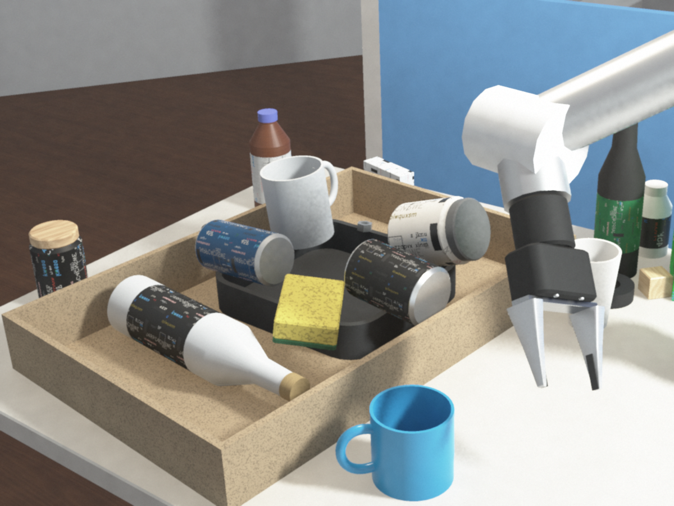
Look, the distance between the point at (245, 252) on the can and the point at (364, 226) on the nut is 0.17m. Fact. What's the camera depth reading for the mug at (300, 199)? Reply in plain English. The depth is 0.995m.
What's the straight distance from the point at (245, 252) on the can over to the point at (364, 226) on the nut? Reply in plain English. Straight line: 0.17m.
